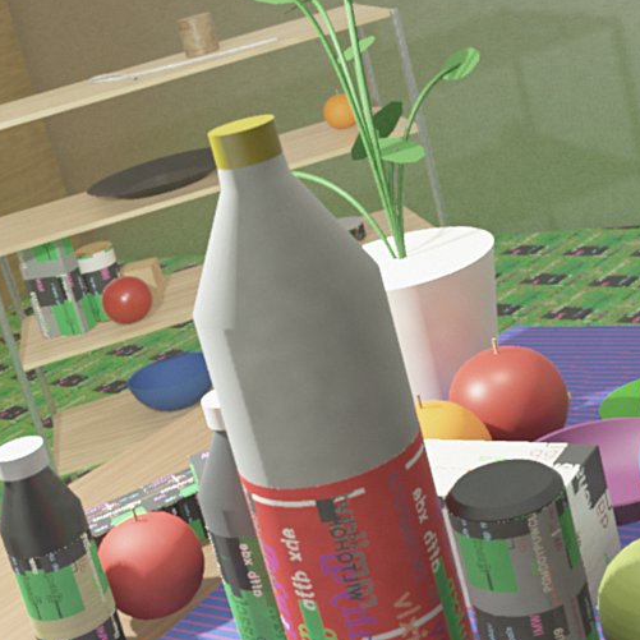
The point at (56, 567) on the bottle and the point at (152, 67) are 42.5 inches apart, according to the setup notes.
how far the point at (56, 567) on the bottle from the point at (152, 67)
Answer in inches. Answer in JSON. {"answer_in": 42.5}
